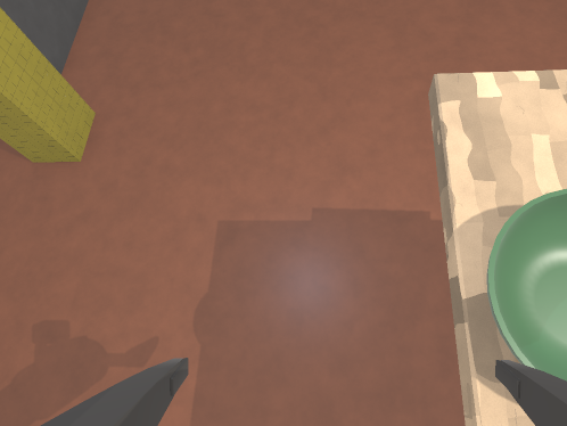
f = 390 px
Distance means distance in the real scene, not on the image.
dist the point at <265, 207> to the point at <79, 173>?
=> 24.1 inches
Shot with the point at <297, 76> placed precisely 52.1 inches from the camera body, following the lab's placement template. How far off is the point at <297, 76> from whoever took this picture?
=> 52.1 inches
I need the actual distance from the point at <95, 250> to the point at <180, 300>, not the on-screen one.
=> 12.1 inches
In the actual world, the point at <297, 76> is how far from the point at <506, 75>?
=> 42.9 inches
